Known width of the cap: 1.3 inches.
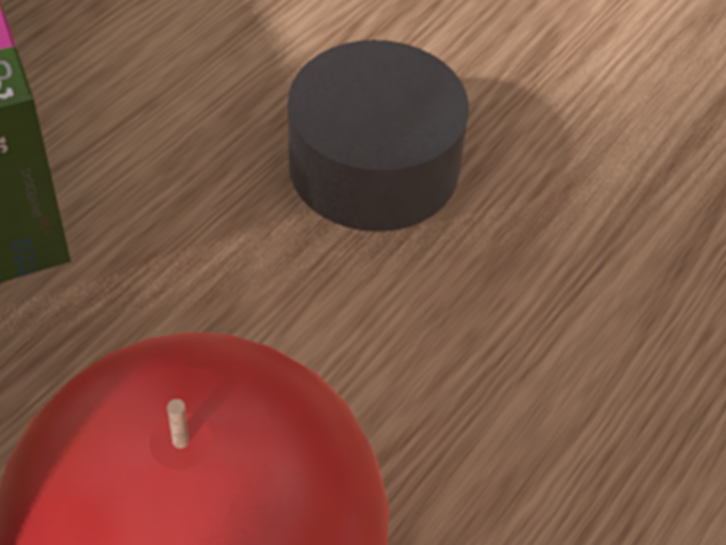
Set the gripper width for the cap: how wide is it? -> 1.3 inches
